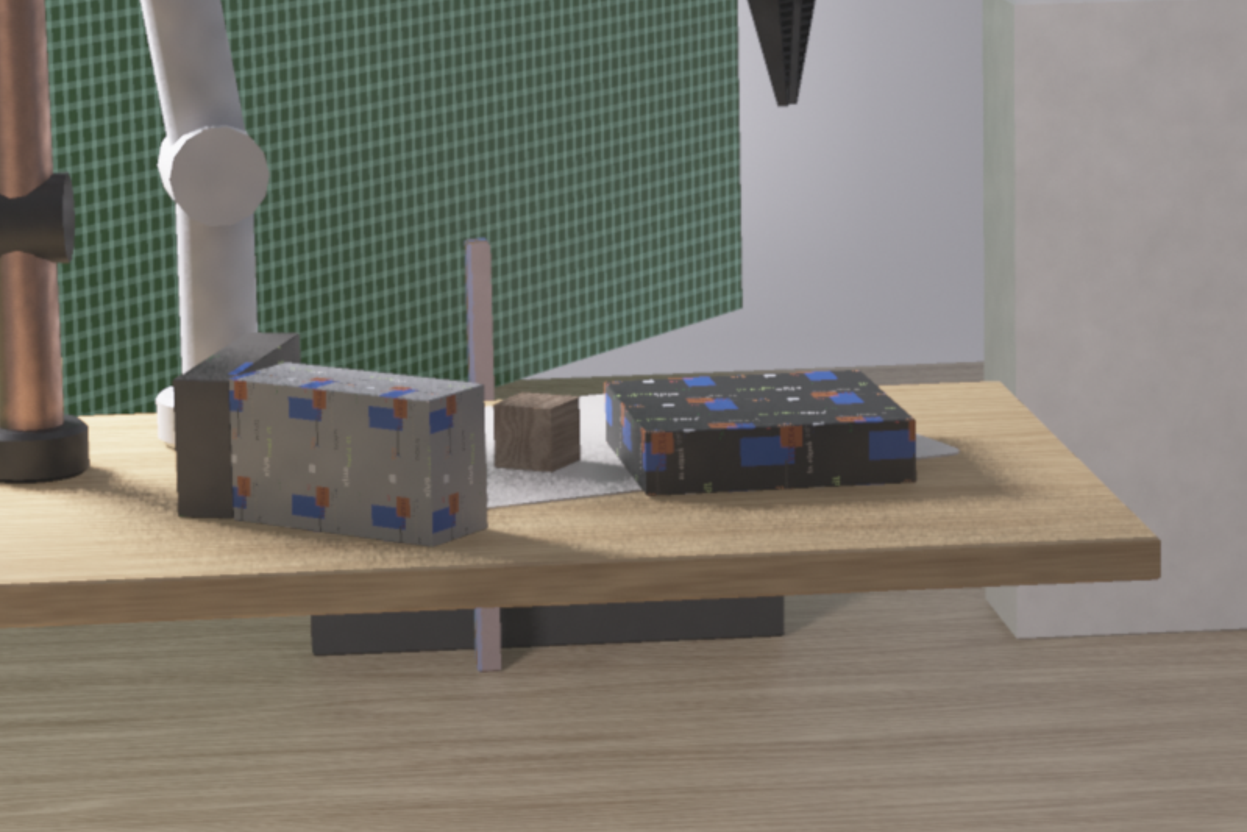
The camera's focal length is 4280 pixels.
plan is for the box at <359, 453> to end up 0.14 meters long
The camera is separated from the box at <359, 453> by 2.74 meters.
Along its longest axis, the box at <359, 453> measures 0.17 meters.
